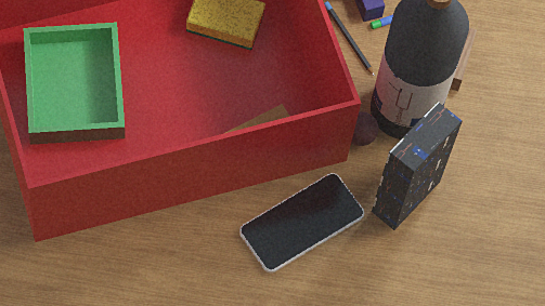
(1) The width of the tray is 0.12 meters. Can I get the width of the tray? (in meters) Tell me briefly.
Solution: 0.12 meters wide.
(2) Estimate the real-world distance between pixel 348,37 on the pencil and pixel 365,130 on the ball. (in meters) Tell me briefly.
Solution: 0.15 meters
